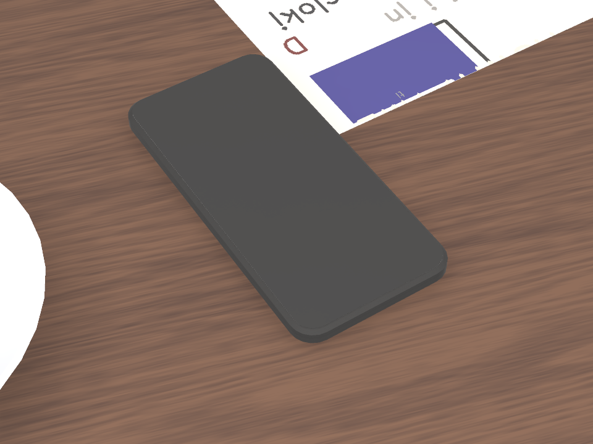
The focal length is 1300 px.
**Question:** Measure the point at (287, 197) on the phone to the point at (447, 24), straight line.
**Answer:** About 135 millimetres, straight-line.

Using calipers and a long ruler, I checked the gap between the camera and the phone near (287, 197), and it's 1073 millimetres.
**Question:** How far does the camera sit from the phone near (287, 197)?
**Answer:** 1073 millimetres, as you mentioned.

